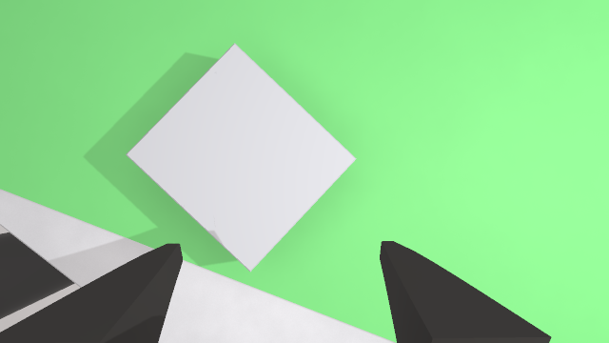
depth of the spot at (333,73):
28.7 centimetres
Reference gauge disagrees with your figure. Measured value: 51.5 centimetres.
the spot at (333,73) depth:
51.5 centimetres
